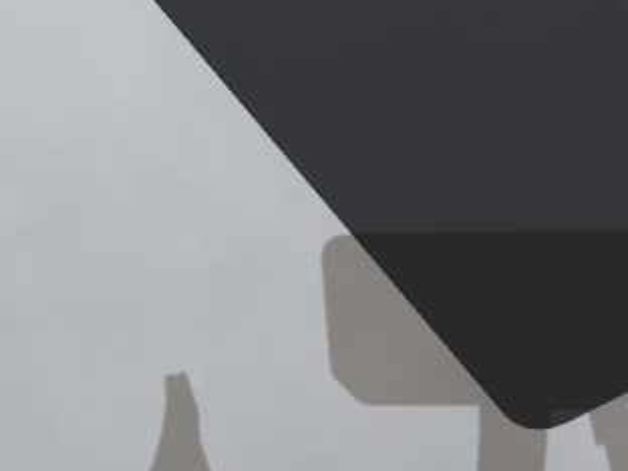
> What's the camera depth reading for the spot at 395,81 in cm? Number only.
18.6
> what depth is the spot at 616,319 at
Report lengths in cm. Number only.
21.6
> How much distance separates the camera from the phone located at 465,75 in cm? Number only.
18.5
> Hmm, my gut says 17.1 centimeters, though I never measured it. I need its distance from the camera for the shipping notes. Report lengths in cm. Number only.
18.5
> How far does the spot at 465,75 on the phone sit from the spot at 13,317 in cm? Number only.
12.5
